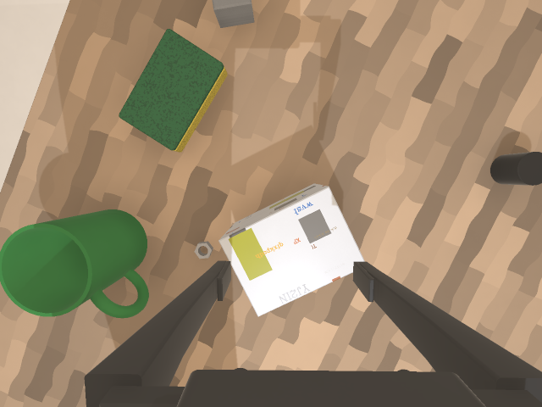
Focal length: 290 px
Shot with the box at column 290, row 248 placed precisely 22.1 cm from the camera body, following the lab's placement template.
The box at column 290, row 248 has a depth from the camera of 22.1 cm.
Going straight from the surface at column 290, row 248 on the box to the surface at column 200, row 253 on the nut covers 12.8 cm.
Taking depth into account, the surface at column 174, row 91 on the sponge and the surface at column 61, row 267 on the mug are 20 cm apart.
